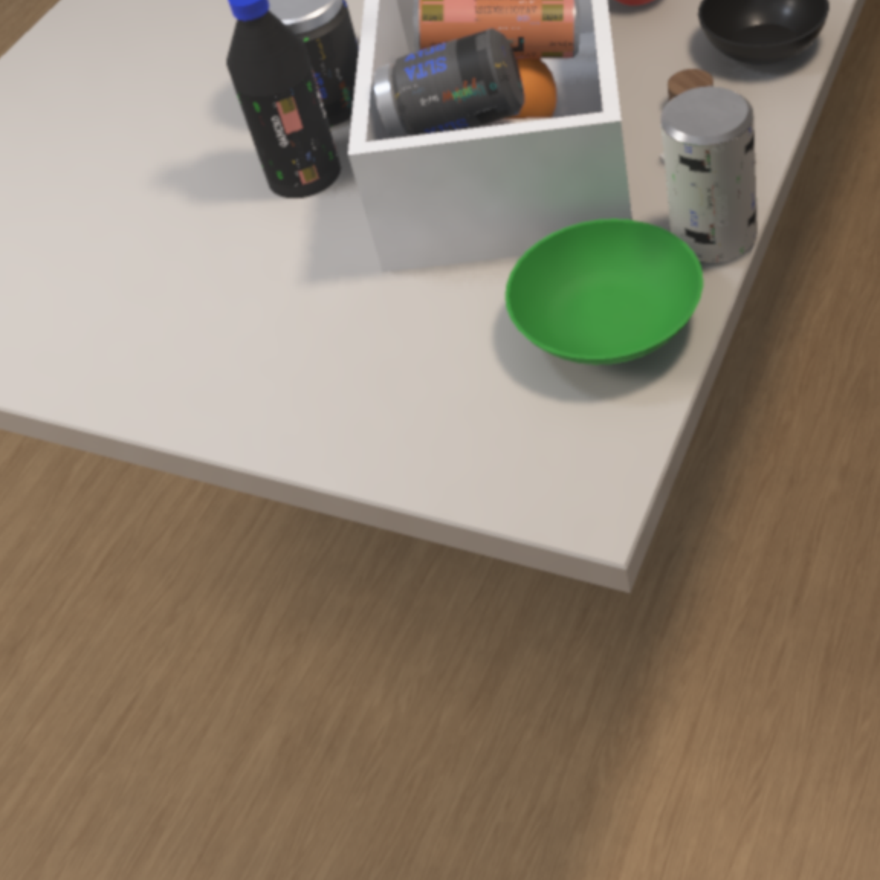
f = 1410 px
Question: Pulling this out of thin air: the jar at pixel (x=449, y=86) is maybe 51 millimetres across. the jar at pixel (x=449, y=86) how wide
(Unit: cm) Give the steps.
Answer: Distance ≈ 105.7 cm
Edges: (435, 47), (461, 128)
Apparent size = √((461 − 435)² + (128 − 47)²) = 85 px
Real size = distance × apparent size ÷ focal length = 105.7 × 85 ÷ 1410 = 6.4 cm
